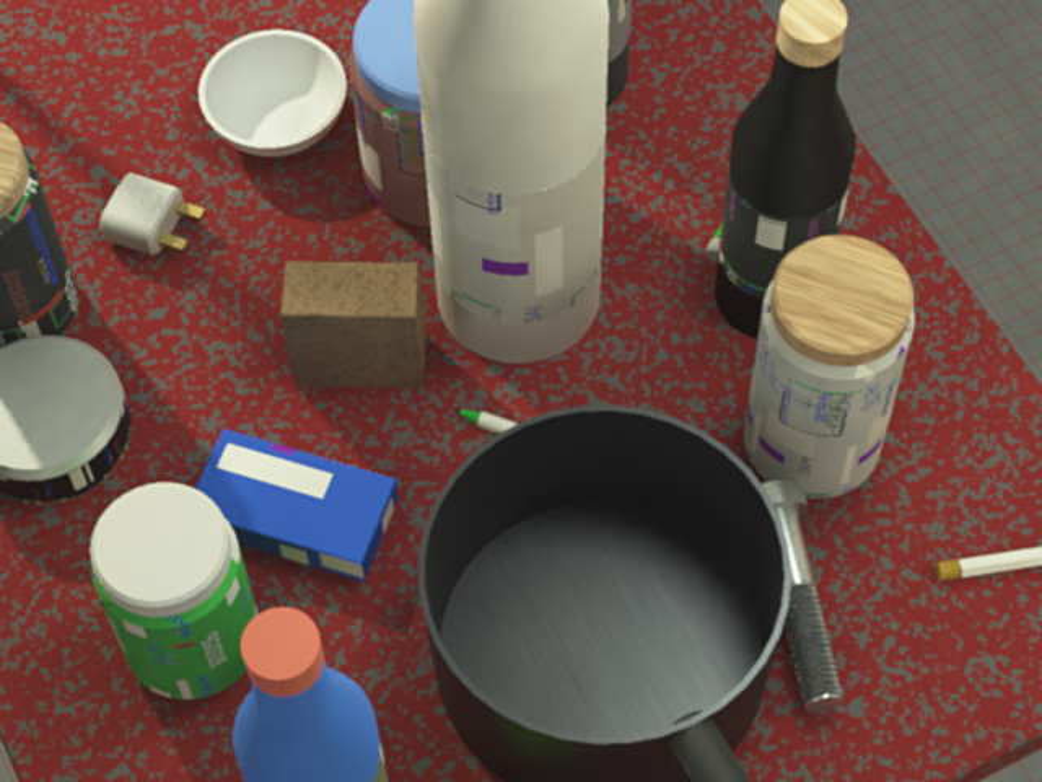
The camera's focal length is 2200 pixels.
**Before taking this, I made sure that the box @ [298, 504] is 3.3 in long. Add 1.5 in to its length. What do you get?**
Going by the figure you gave, it's 4.8 in.

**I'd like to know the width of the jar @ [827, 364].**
2.3 in

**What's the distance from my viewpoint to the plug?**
Depth: 40.1 in.

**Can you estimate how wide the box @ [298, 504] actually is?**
1.8 in

